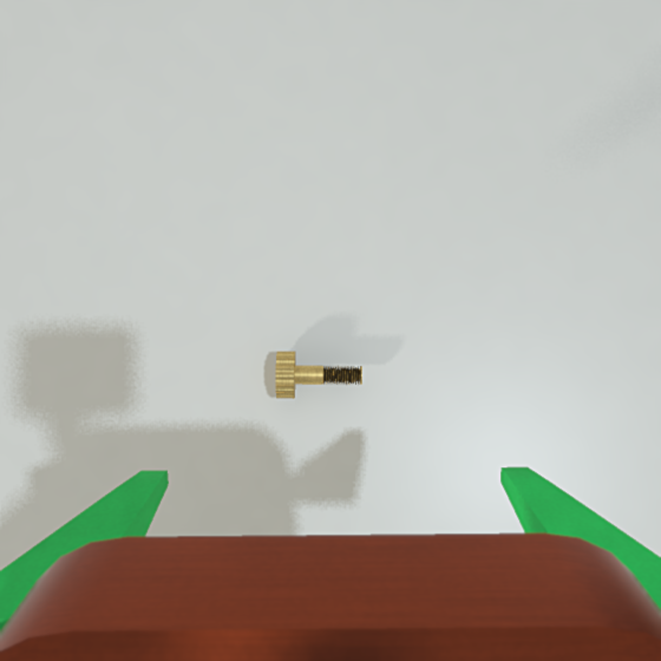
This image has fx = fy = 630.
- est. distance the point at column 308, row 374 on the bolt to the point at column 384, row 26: 16.5 cm
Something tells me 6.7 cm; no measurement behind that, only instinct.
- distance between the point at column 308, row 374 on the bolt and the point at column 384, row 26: 16.5 cm
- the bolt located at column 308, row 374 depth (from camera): 25.2 cm
